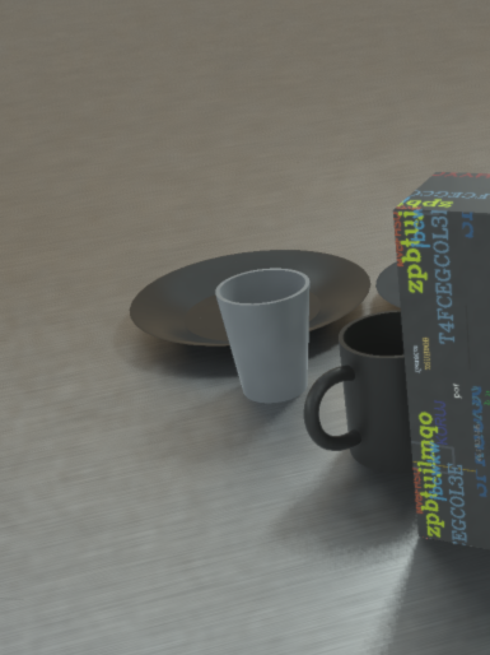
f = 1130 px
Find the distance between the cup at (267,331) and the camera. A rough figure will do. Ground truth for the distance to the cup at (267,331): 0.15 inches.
That 0.15 inches doesn't fit this picture. I'd estimate 32 inches.
